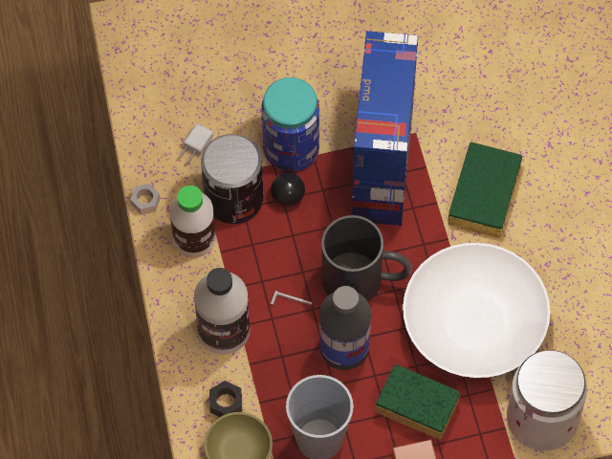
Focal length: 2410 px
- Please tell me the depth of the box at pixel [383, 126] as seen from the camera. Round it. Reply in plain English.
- Approximately 9 feet.
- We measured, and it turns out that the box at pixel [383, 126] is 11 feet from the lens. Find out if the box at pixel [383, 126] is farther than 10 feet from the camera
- Yes
